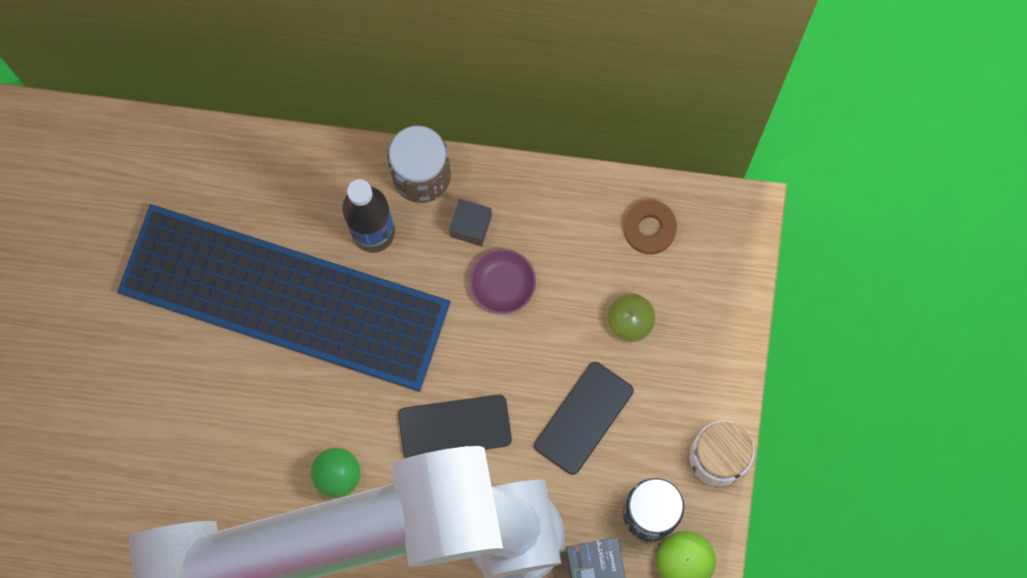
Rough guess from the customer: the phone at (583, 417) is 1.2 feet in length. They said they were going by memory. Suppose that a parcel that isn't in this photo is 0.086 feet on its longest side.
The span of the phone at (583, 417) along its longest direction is 0.5 feet.
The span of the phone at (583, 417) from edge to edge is 0.2 feet.
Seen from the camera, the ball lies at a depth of 8.7 feet.
